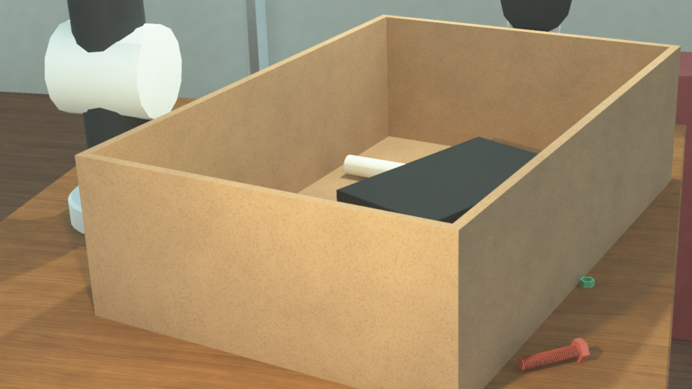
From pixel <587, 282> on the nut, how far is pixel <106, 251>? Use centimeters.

roughly 47.9 cm

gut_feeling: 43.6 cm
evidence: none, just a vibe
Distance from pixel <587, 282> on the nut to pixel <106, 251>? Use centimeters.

roughly 47.9 cm

